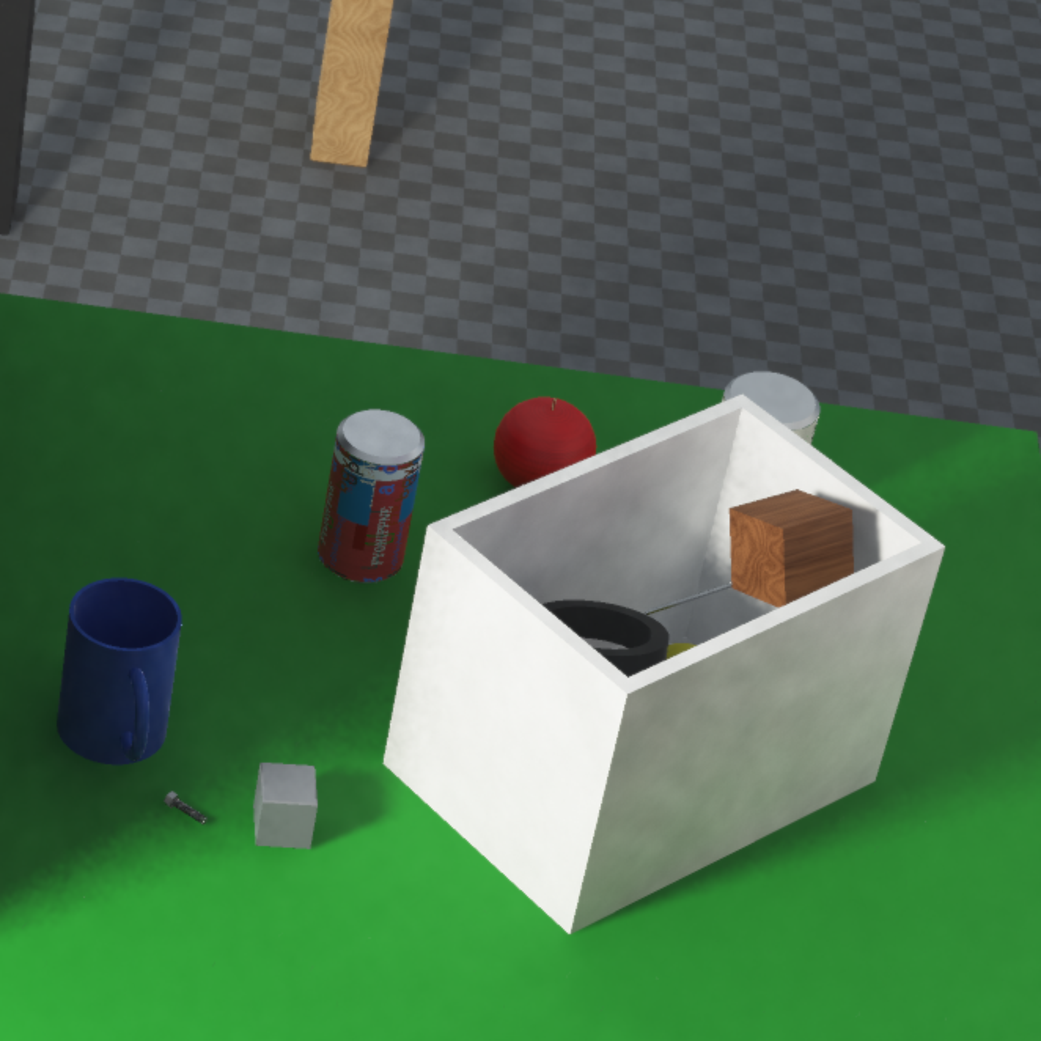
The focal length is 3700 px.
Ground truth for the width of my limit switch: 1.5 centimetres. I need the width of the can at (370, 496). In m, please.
0.06
